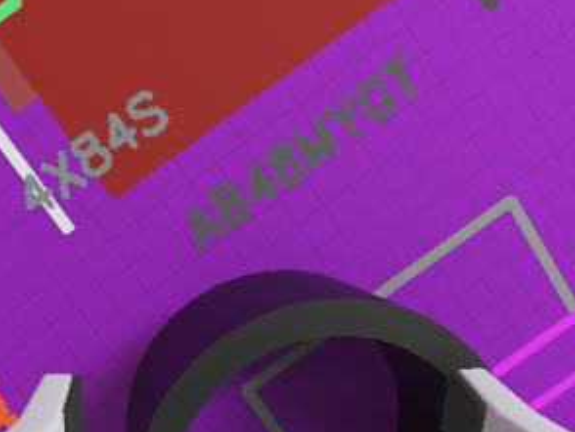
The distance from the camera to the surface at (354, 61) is 0.196m.
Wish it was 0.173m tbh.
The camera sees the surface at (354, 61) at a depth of 0.196m.
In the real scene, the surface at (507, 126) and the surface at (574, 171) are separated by 0.026m, point to point.
